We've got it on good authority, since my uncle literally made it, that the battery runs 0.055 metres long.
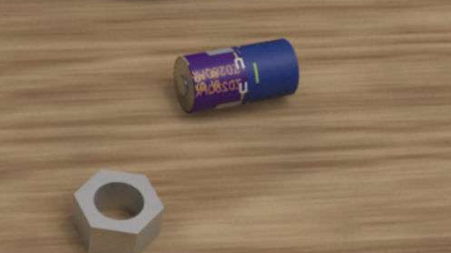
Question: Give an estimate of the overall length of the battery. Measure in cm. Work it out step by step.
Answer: Actual size = 5.5 cm (your figure)
There's nothing to calculate: the length is 5.5 cm.
